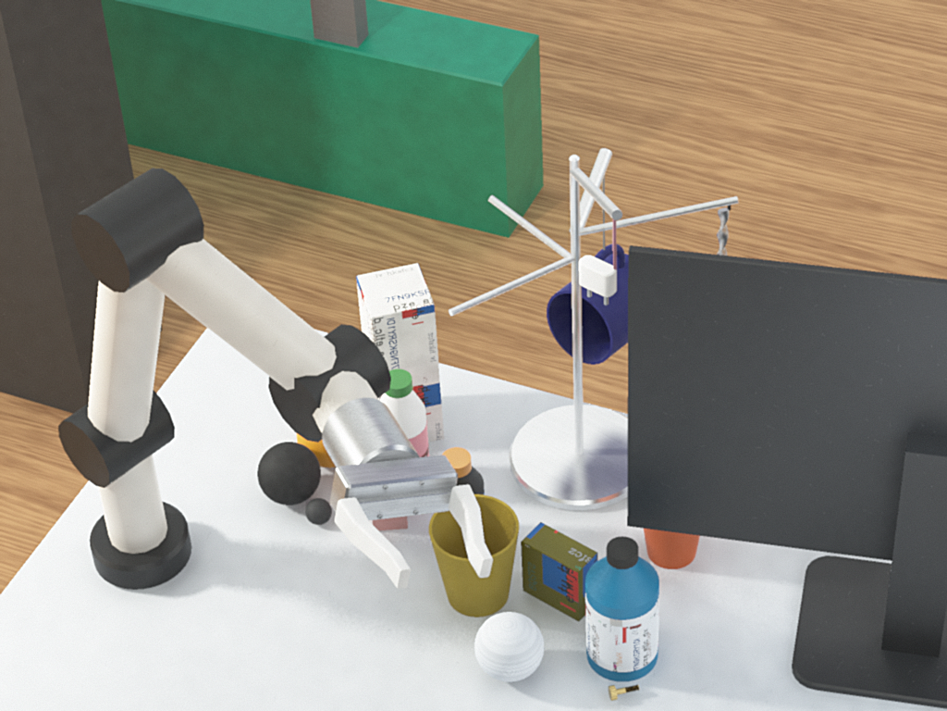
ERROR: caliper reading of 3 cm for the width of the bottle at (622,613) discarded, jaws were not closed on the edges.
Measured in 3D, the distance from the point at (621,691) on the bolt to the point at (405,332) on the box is 43 cm.
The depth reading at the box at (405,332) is 228 cm.
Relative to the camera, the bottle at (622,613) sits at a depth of 208 cm.
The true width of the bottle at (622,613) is 7 cm.
